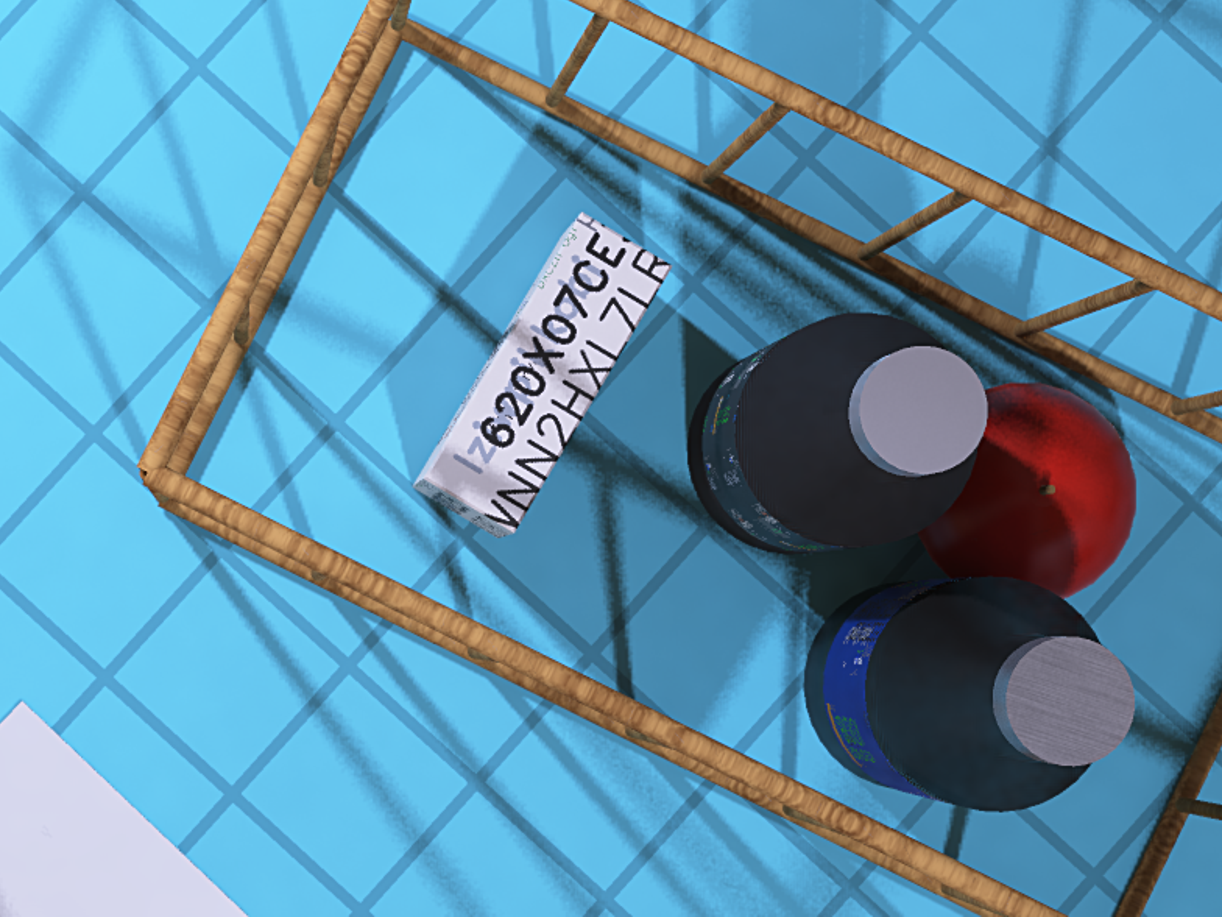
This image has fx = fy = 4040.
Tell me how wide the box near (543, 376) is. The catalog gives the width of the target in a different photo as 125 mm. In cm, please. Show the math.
Distance ≈ 110.7 cm
Edge pixels: (494, 348), (589, 404)
Size in the image = sqrt((589 - 494)^2 + (404 - 348)^2) = 110 px
Actual size = distance * size in the image / focal length = 110.7 * 110 / 4040 = 3.0 cm
